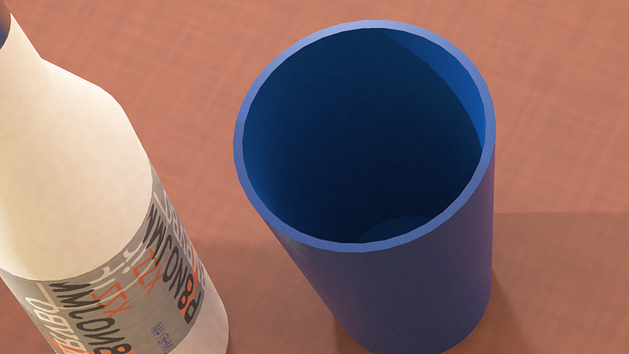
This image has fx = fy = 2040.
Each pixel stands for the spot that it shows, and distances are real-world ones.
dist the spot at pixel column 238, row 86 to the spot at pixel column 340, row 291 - 6 inches
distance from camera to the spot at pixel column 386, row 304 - 26 inches
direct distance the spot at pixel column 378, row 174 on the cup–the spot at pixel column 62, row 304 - 5 inches
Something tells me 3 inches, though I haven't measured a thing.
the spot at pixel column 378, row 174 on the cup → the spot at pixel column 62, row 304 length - 5 inches
